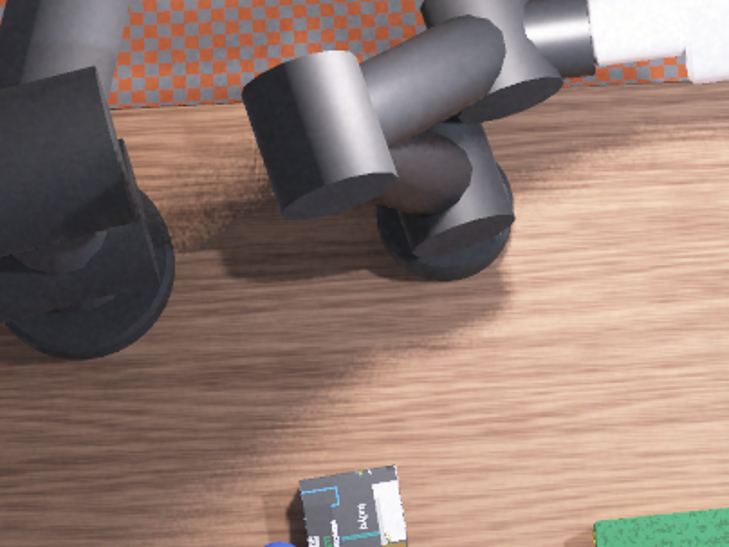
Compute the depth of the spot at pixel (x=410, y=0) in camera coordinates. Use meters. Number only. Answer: 2.85
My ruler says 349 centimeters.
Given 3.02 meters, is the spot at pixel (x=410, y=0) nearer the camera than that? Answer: no
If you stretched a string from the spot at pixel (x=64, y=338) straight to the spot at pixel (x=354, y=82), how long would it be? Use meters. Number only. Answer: 0.48
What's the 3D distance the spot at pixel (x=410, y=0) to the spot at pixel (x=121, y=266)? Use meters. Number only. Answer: 1.14
